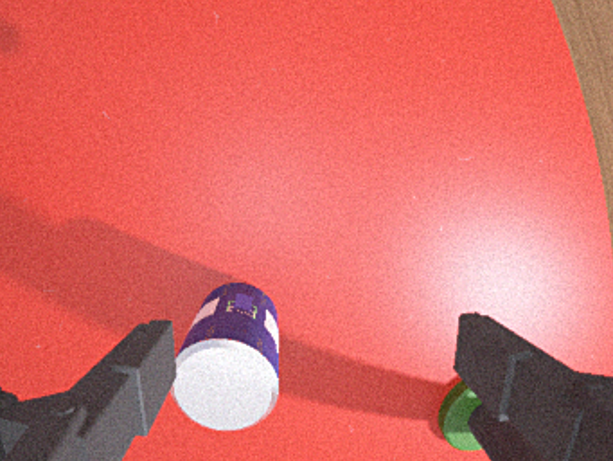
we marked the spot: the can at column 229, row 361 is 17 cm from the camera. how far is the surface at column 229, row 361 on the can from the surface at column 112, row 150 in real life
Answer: 14.8 cm
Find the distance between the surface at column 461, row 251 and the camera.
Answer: 26.2 cm
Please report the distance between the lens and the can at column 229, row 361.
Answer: 17 cm
